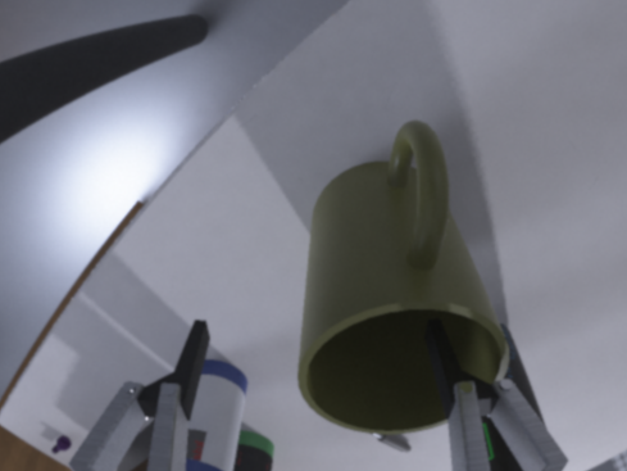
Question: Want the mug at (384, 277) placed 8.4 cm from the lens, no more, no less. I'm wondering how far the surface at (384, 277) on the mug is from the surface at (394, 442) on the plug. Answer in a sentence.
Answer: The vector from the surface at (394, 442) on the plug to the surface at (384, 277) on the mug has a length of 27.4 cm.

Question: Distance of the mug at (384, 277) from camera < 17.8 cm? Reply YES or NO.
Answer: YES

